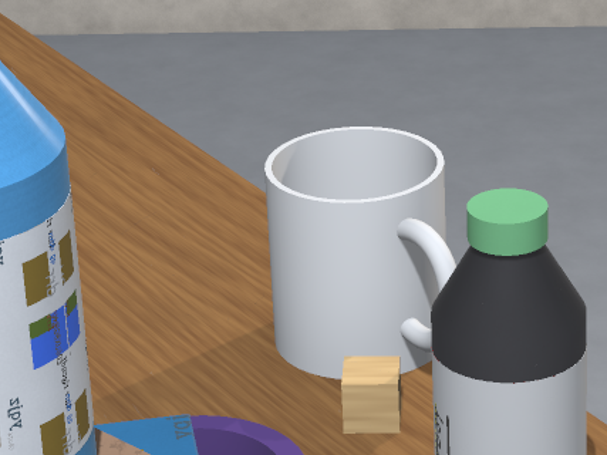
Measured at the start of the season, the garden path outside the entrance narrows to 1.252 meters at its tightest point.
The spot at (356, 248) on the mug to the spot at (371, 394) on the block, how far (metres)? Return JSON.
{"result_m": 0.065}
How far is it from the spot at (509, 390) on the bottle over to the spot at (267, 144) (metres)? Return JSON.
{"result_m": 2.68}
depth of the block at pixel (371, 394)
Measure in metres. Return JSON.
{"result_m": 1.056}
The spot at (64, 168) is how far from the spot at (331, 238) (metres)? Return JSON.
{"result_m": 0.406}
